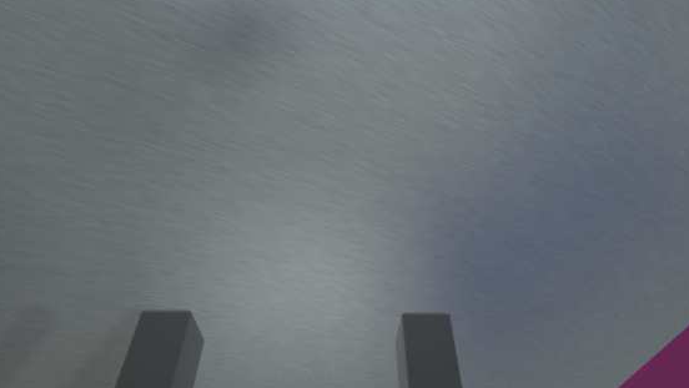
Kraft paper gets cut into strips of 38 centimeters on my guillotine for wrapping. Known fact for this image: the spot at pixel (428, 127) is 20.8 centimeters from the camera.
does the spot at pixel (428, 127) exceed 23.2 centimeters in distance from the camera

No

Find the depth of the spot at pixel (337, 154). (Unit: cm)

Approx. 20.6 centimeters

